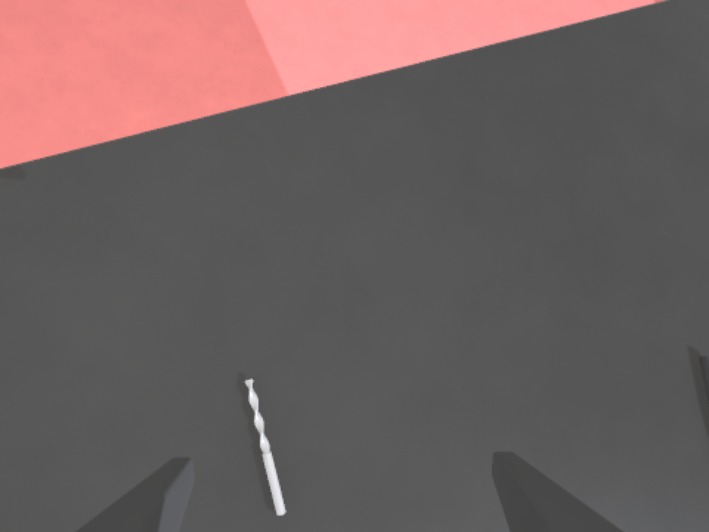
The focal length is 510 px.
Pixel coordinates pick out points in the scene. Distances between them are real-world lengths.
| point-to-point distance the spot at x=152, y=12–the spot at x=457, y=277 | 104.8 centimetres |
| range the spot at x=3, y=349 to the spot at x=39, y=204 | 7.2 centimetres |
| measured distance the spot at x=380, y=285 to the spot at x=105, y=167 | 16.2 centimetres |
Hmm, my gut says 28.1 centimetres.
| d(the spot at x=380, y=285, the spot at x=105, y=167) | 16.2 centimetres |
